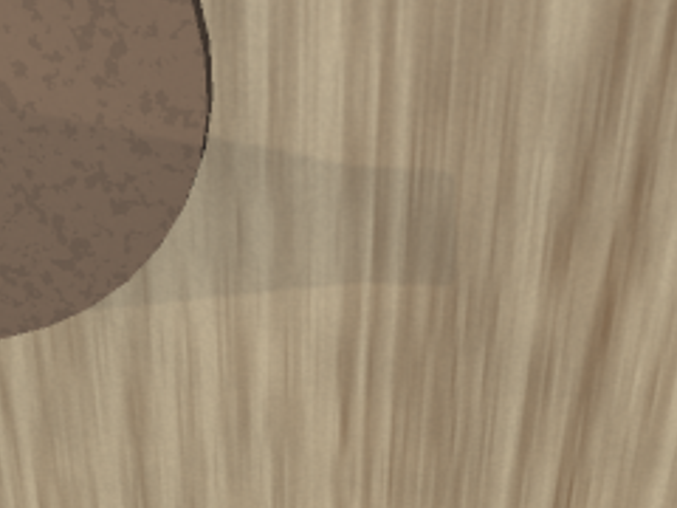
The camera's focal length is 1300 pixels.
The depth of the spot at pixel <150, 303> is 189 mm.
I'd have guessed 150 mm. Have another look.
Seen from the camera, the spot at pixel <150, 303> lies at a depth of 189 mm.
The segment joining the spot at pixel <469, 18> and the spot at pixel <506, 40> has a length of 5 mm.
